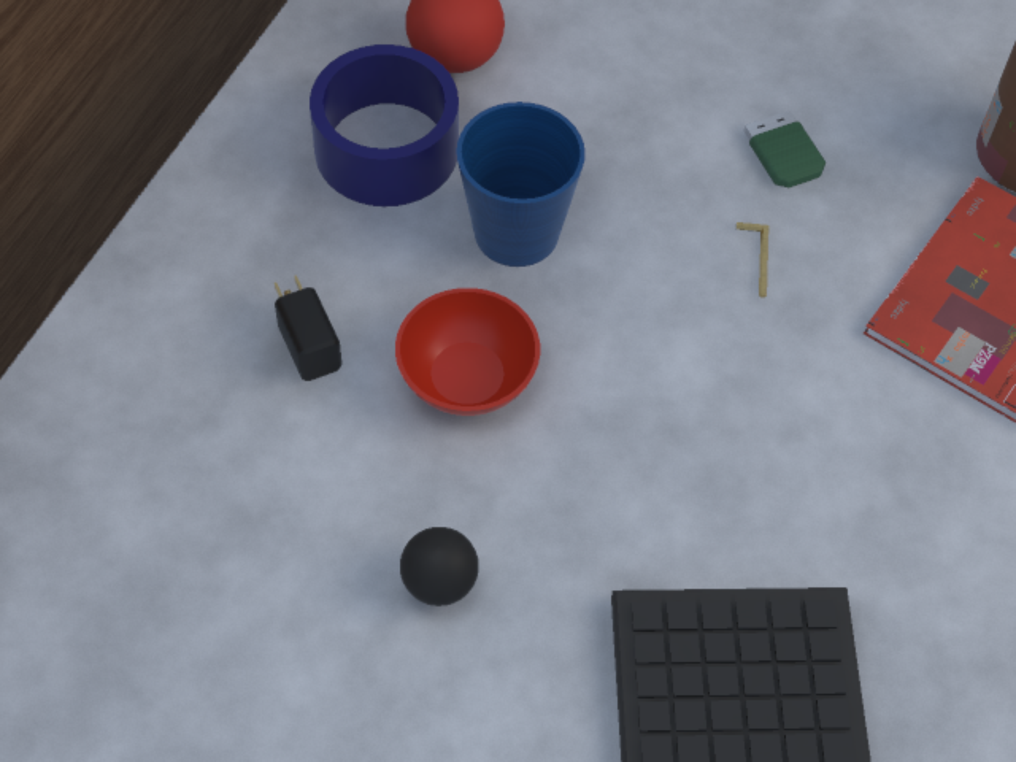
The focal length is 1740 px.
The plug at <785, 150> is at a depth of 112.3 centimeters.
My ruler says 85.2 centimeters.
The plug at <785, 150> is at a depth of 85.2 centimeters.
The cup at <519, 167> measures 5.4 centimeters across.
